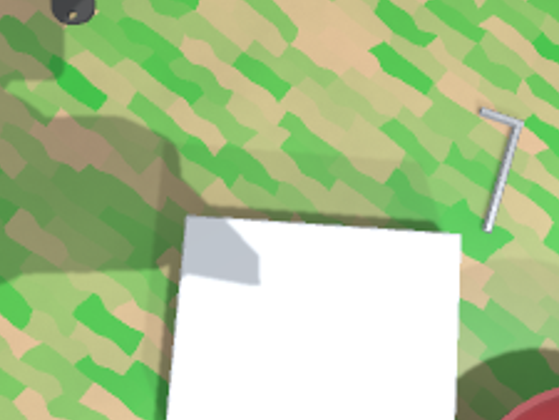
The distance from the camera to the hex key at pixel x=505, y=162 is 32.2cm.
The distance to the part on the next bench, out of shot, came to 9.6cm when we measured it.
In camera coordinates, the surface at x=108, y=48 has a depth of 33.2cm.
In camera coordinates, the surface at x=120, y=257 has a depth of 32.1cm.
